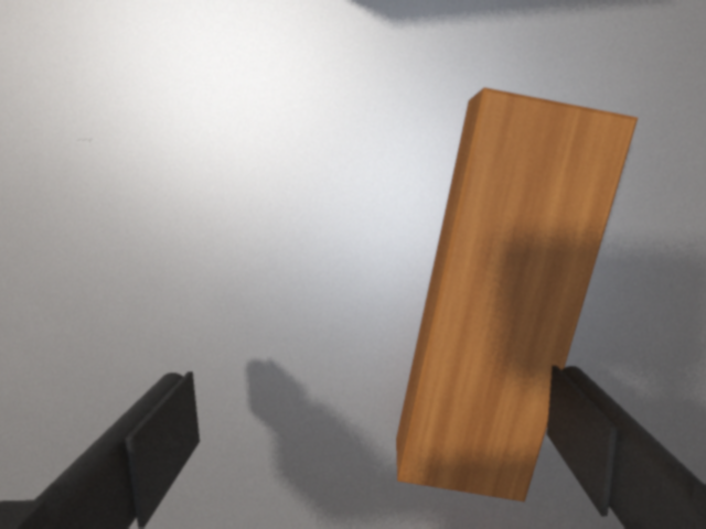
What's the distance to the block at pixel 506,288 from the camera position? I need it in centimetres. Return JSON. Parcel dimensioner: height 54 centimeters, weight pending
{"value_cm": 13.3}
